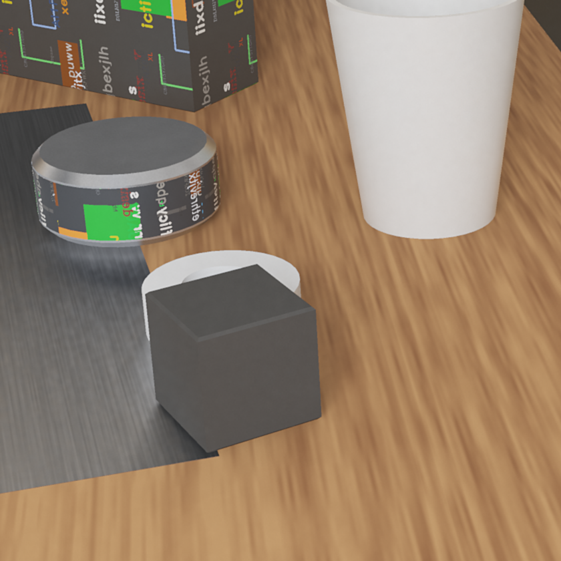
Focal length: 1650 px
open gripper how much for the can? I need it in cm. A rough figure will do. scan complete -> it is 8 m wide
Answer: About 8 centimeters, going by the photo. Is 8 m a typo?
